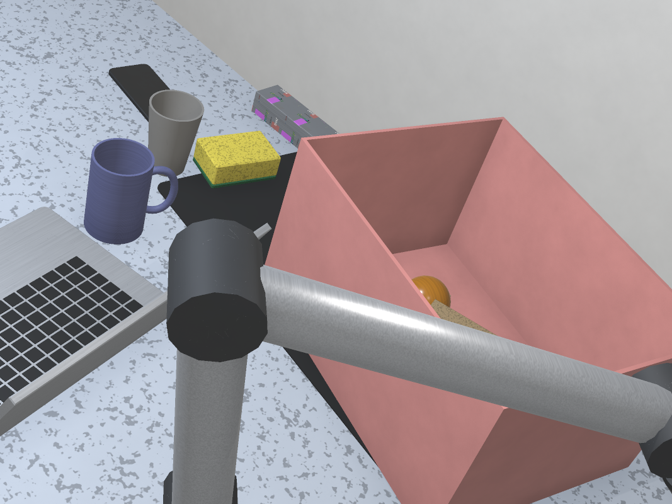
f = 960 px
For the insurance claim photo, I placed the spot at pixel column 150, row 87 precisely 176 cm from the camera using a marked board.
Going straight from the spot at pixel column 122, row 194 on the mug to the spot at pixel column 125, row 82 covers 44.2 cm.
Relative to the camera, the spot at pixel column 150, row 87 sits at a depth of 176 cm.
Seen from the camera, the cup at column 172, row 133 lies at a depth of 152.6 cm.
